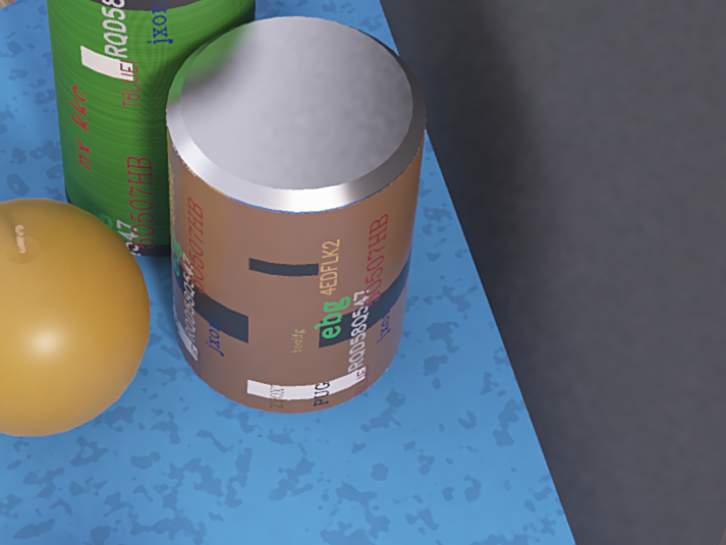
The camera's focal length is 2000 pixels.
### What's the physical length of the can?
12.6cm

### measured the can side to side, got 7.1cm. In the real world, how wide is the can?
7.1cm

